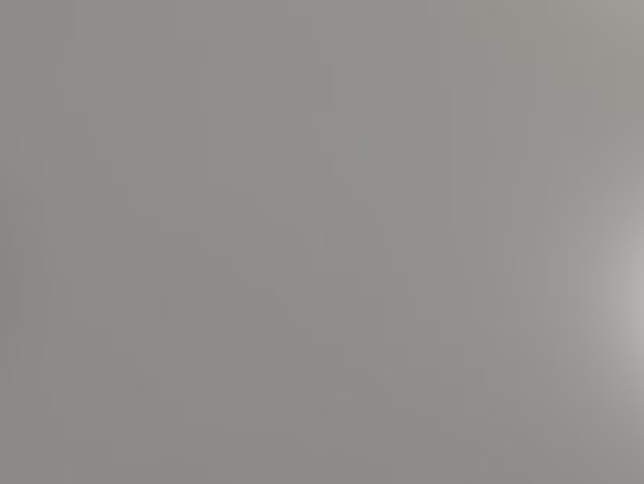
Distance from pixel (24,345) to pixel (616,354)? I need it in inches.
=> 8.3in
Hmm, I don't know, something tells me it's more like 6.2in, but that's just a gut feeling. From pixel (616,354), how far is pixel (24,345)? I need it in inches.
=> 8.3in
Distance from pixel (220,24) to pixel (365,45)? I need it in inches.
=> 1.9in
